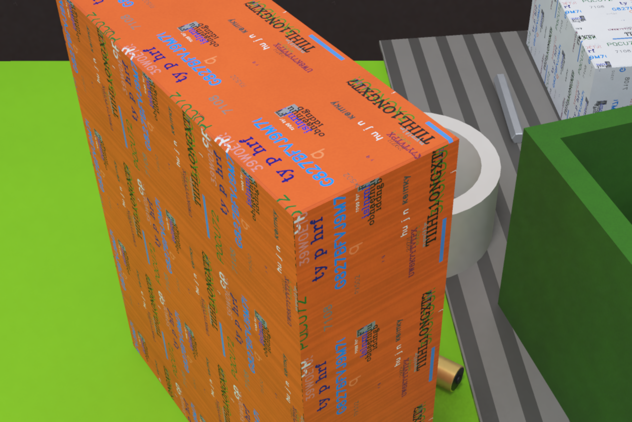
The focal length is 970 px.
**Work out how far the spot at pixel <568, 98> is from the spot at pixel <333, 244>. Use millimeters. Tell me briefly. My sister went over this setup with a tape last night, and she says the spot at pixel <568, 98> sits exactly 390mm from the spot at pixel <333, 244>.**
Based on your figure, 390 mm.

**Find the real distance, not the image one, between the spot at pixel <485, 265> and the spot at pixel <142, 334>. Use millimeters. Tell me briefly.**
It comes to 196 mm.

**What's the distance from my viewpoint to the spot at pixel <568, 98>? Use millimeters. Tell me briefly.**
It's 633 mm away.

